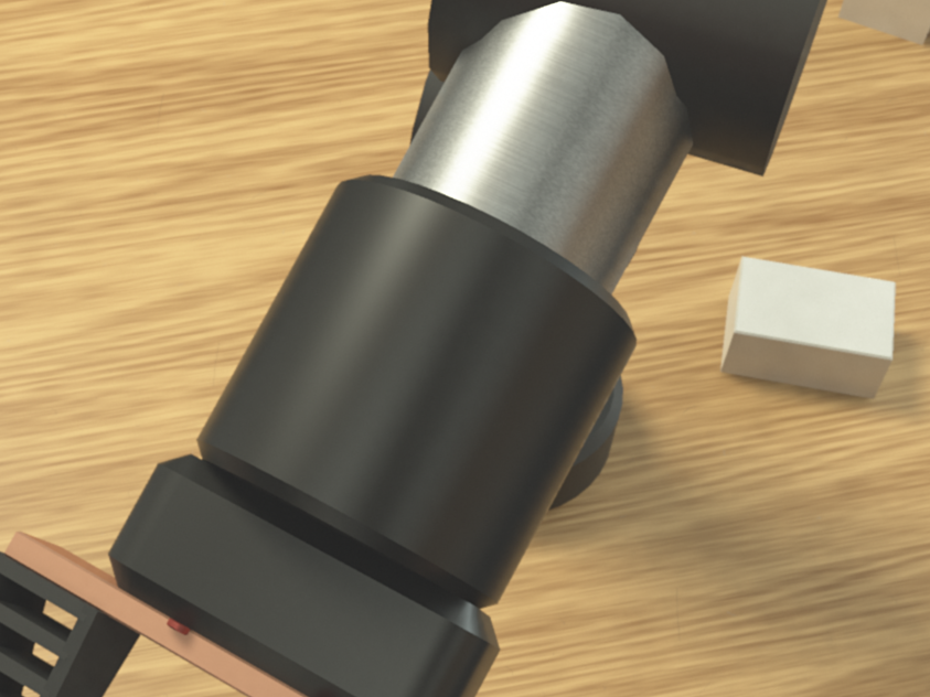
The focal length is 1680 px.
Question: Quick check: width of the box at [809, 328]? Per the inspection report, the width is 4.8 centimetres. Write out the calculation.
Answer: Real size = 4.8 cm (as stated)
Answer: 4.8 cm
